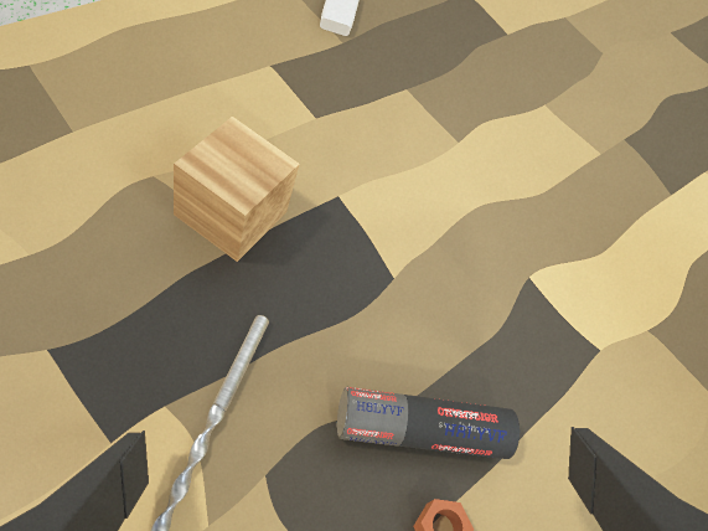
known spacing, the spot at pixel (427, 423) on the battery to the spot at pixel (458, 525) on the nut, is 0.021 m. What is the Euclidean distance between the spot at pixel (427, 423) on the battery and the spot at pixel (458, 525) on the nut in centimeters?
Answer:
Taking depth into account, the spot at pixel (427, 423) on the battery and the spot at pixel (458, 525) on the nut are 2.1cm apart.
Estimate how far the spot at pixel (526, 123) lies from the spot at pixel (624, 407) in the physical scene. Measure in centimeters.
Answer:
The 3D distance between the spot at pixel (624, 407) and the spot at pixel (526, 123) comes to 9cm.
